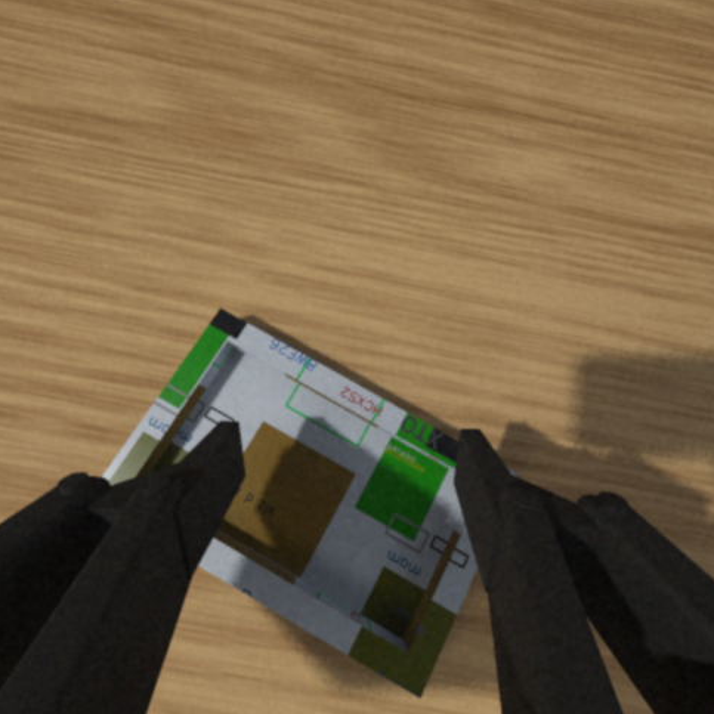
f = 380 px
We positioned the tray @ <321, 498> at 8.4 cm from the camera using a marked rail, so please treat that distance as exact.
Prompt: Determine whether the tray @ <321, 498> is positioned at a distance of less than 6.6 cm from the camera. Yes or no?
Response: No.

